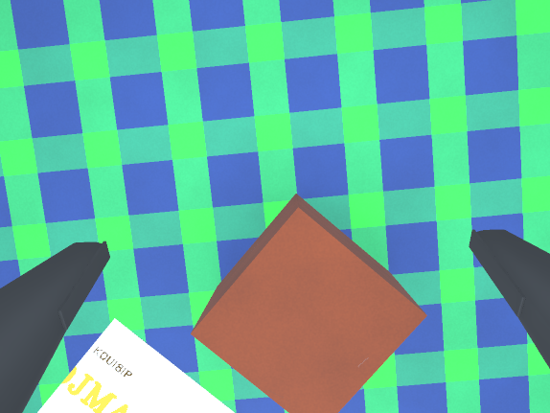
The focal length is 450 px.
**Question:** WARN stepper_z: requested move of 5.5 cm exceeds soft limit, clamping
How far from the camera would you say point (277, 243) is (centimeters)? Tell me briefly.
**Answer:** Approximately 13.7 cm.

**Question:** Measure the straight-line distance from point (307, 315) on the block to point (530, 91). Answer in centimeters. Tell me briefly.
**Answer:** 13.1 cm

